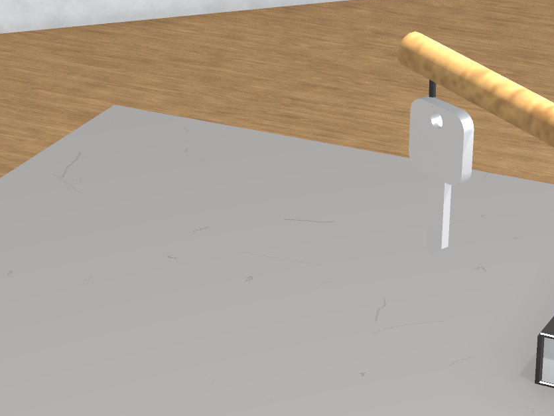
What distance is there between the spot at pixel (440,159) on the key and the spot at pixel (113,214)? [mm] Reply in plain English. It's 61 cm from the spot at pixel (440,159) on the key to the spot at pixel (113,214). According to the information above, 610mm.
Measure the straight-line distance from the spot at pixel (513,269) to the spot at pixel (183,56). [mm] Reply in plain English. It comes to 3231mm.
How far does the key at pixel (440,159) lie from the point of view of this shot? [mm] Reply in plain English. It's 478mm away.
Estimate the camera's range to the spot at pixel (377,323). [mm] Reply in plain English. Depth: 945mm.
